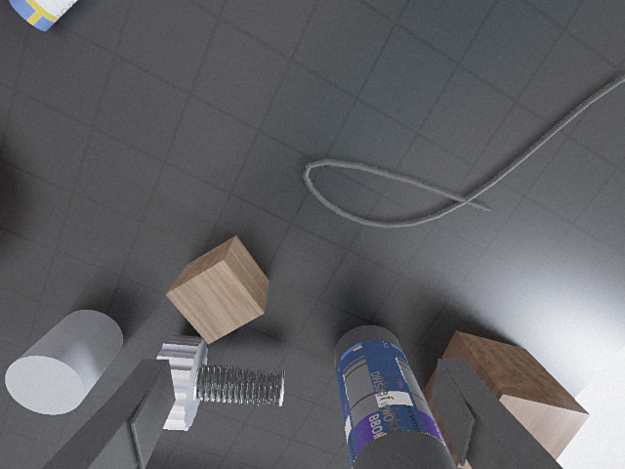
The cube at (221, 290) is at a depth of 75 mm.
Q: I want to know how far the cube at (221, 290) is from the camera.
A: 75 mm
